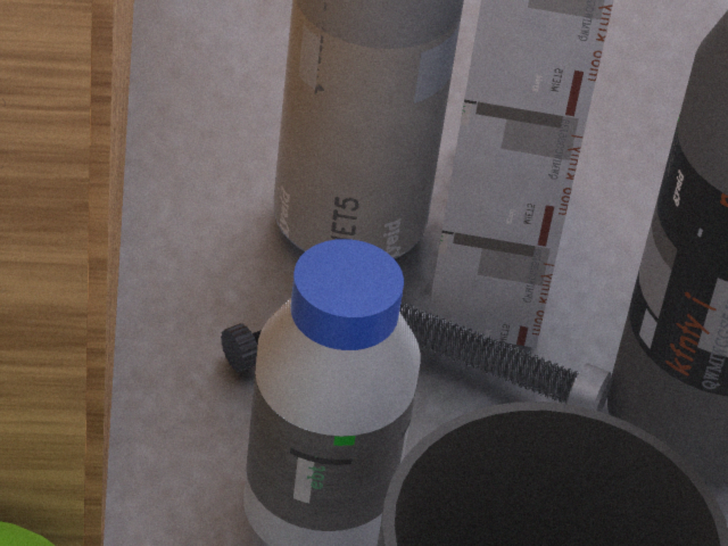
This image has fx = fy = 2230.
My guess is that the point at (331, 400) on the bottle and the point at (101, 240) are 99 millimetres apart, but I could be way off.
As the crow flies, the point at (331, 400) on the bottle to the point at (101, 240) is 107 millimetres.
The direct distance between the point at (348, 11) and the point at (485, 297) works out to 107 millimetres.
